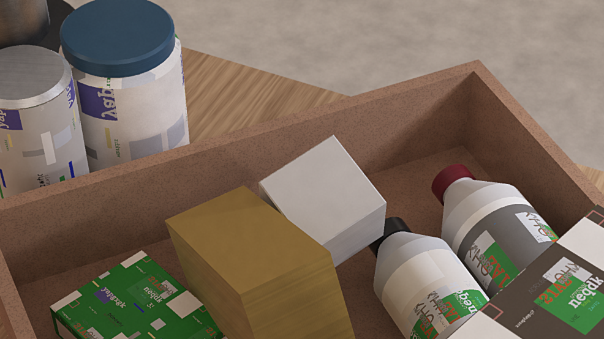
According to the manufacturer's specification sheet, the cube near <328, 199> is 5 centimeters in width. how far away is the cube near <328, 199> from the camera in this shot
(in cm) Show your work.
True size ~ 5.0 cm (as stated)
Endpoints: (297, 226), (364, 174)
Apparent size = sqrt((364 - 297)**2 + (226 - 174)**2) = 85 px
Focal length ~ 1150 px
Distance from the camera = focal length * true size / apparent size = 1150 * 5.0 / 85 = 67.6 cm
